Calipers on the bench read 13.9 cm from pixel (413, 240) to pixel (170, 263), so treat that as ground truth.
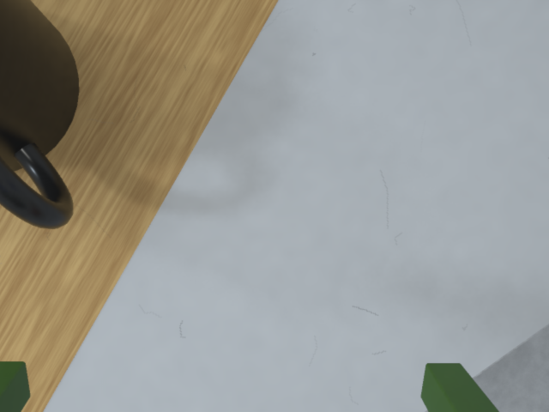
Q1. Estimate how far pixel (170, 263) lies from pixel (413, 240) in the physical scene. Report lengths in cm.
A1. 13.9

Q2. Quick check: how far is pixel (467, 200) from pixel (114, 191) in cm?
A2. 20

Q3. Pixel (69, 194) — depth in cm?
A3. 21.3

